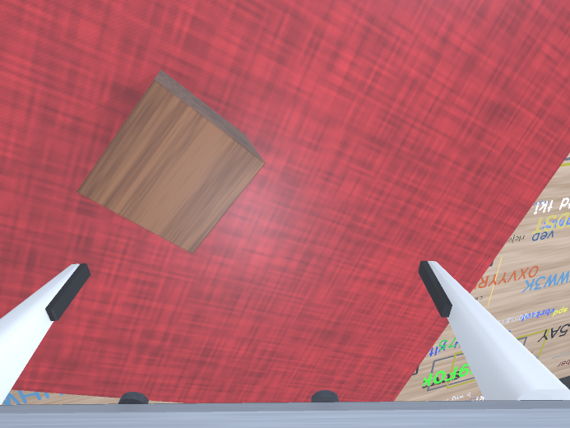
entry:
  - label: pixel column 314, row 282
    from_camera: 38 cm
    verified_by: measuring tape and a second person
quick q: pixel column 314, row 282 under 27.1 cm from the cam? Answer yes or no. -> No
